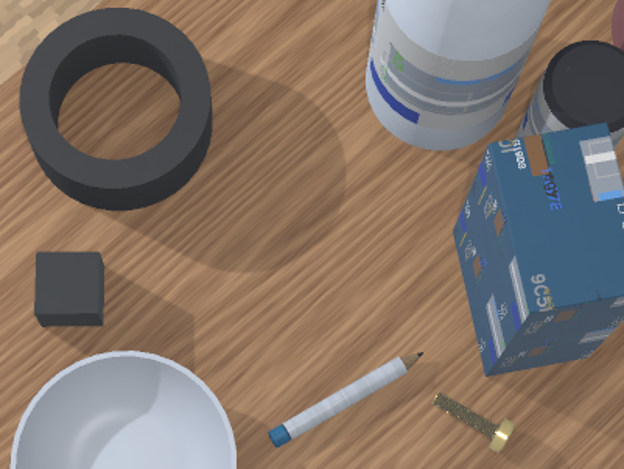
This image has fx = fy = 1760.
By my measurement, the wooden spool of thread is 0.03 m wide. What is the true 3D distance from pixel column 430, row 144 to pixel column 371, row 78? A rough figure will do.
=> 0.05 m.
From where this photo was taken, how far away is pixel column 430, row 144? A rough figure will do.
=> 1.04 m.
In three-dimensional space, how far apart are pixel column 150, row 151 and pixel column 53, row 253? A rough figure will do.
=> 0.08 m.
